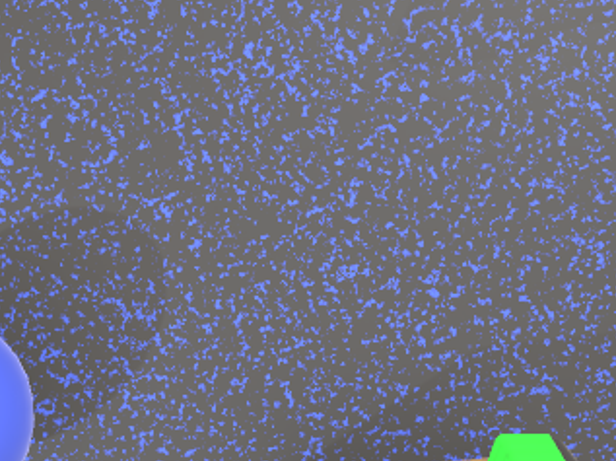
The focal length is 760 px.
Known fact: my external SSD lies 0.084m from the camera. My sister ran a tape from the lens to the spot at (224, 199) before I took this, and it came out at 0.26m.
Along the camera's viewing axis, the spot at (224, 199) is 0.26m out.
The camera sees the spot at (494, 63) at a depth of 0.27m.
